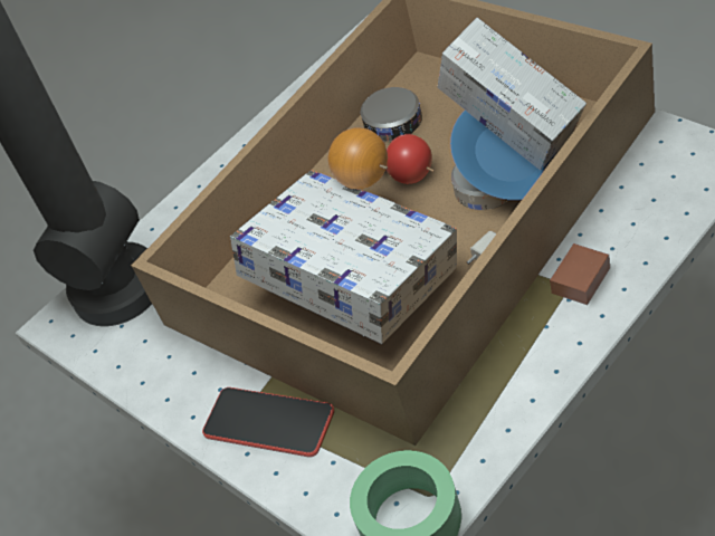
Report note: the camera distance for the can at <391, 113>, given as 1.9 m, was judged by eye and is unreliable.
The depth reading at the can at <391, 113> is 1.7 m.
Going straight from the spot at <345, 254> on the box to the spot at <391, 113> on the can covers 0.3 m.
